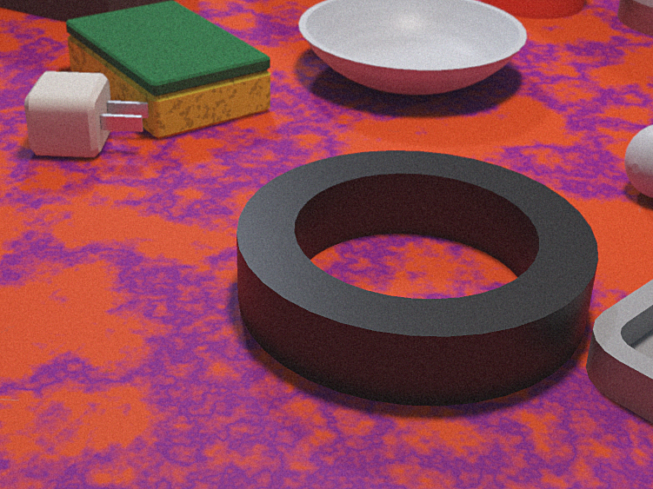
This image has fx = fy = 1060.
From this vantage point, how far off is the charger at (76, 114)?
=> 0.404 metres
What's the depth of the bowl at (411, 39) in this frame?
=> 0.525 metres
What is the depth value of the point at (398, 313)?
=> 0.291 metres
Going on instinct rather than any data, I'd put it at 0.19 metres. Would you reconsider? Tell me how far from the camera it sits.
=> 0.291 metres
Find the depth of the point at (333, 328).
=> 0.289 metres
